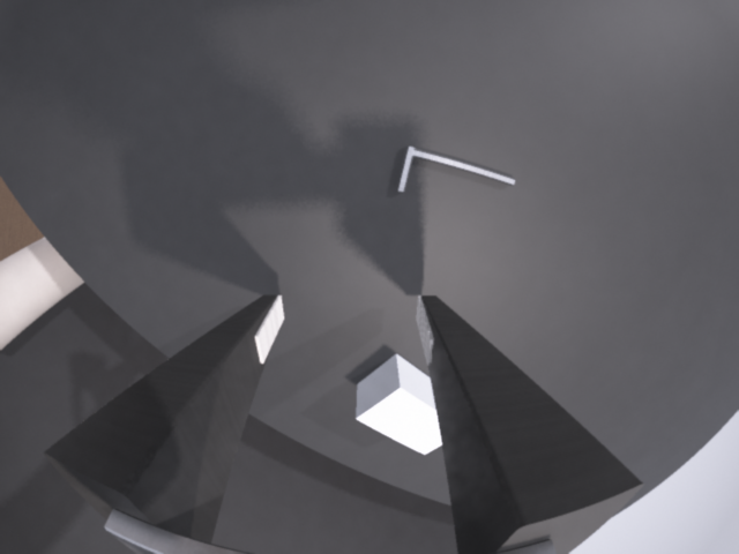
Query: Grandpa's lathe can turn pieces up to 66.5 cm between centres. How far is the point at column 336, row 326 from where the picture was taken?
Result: The camera sees the point at column 336, row 326 at a depth of 16.4 cm.
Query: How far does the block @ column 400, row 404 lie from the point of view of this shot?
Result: The distance between the lens and the block @ column 400, row 404 is 15.3 cm.
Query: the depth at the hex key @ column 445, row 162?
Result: The hex key @ column 445, row 162 has a depth from the camera of 12.5 cm.
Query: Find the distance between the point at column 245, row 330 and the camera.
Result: Seen from the camera, the point at column 245, row 330 lies at a depth of 10.2 cm.
